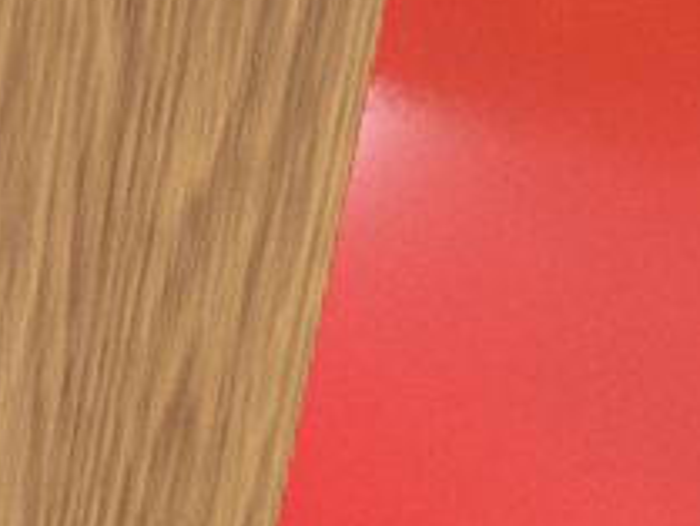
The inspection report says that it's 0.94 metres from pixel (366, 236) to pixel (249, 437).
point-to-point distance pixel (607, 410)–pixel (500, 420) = 0.08 metres
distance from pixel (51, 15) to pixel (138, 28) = 0.016 metres
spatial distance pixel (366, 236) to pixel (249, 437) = 0.94 metres
